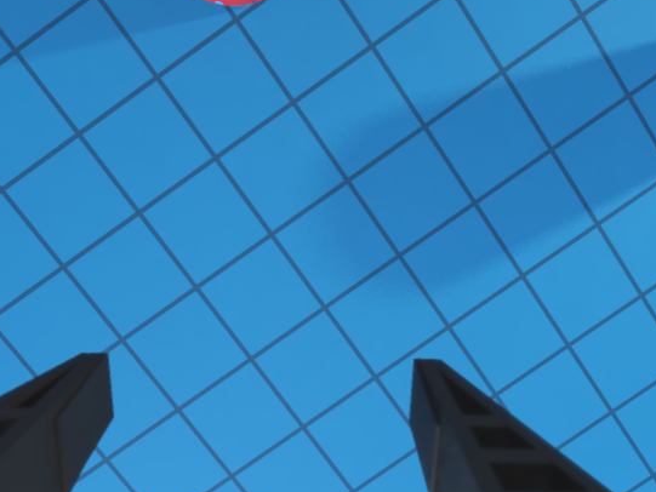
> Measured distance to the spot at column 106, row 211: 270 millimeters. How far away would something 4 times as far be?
That comes to 1080 millimeters.
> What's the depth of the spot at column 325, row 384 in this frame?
292 millimeters.
